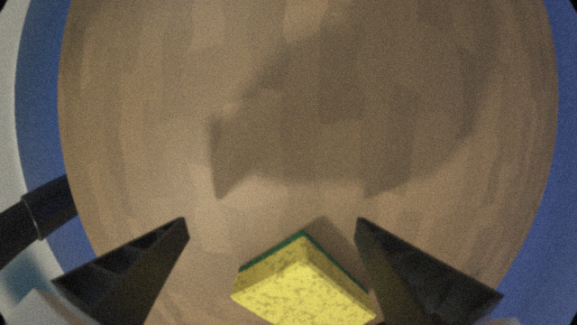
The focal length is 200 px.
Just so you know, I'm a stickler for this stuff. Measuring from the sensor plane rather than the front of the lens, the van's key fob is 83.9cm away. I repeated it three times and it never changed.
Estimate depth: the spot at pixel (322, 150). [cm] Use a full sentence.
The distance from the camera to the spot at pixel (322, 150) is 10.5cm.
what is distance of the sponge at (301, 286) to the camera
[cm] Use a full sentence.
Relative to the camera, the sponge at (301, 286) sits at a depth of 9.6cm.
